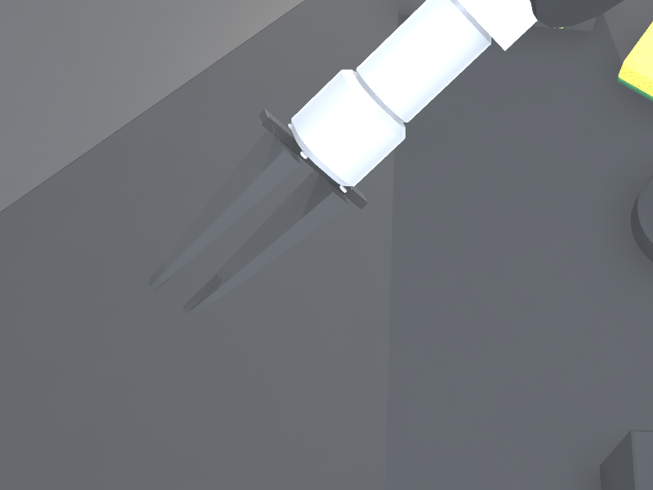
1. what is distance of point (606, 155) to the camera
about 1081 mm
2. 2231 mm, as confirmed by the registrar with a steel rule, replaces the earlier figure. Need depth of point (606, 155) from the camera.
2231 mm
